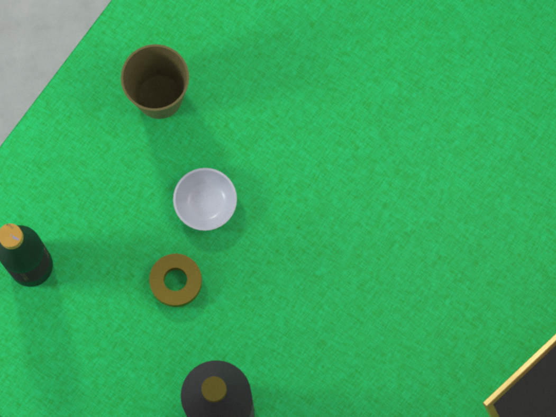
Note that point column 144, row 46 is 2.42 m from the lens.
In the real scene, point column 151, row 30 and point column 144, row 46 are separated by 0.1 m, point to point.
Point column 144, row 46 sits 2.42 m from the camera.
